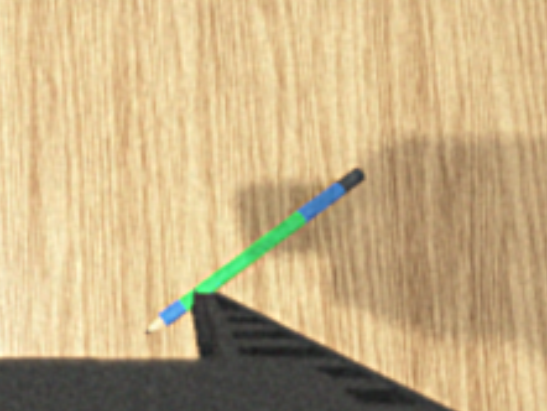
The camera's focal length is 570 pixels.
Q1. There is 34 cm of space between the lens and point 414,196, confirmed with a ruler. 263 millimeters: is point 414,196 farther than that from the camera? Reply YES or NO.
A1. YES

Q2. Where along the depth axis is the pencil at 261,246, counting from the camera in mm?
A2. 308 millimeters

